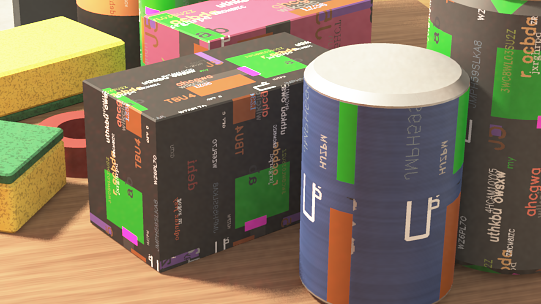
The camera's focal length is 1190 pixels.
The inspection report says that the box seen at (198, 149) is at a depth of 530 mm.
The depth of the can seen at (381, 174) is 477 mm.
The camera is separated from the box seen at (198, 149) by 530 mm.
